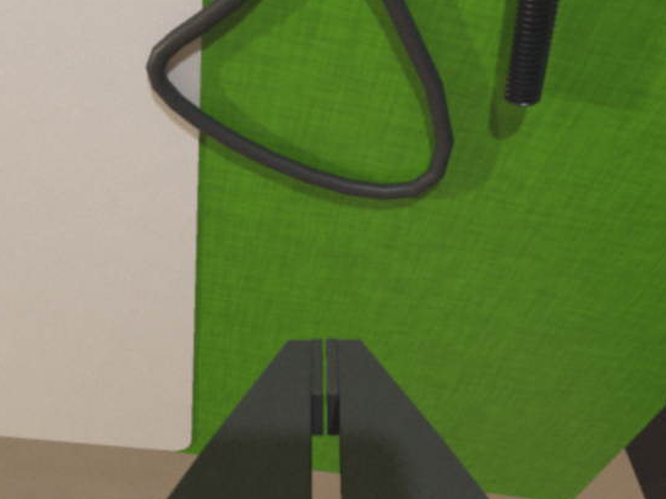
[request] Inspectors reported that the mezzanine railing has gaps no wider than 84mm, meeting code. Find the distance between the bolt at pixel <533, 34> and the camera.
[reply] 192mm from the camera.
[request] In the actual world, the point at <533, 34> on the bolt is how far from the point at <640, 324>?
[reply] Just about 161mm.
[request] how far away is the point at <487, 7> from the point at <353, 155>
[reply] Looks like 66mm.
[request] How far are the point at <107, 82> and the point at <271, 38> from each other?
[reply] They're about 57mm apart.
